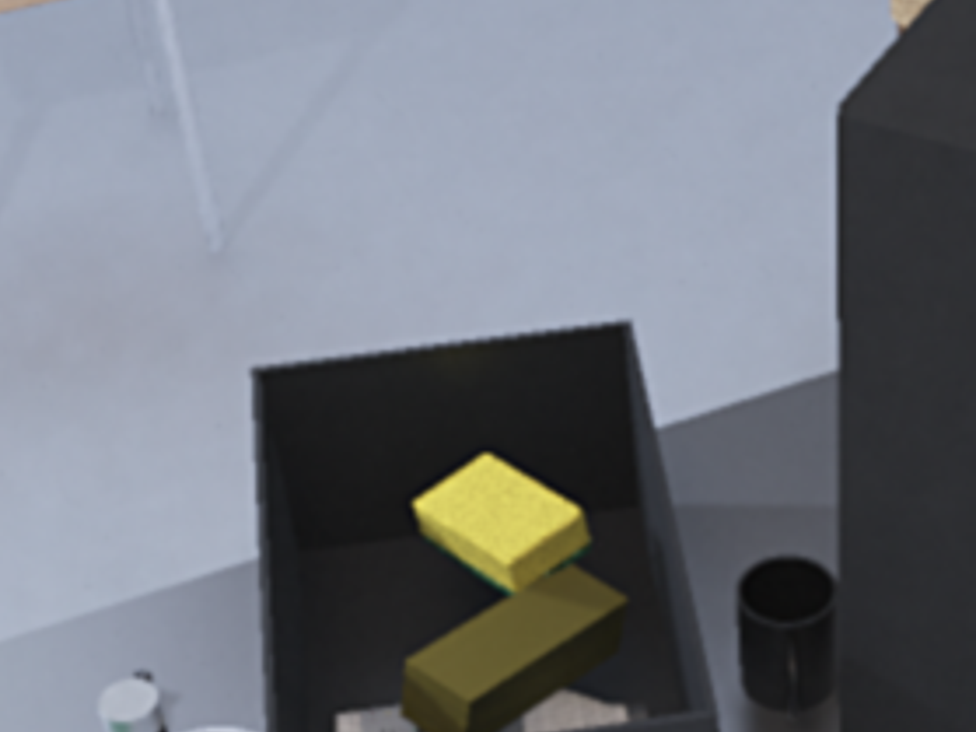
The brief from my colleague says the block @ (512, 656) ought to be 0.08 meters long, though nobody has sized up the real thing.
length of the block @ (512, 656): 0.16 meters
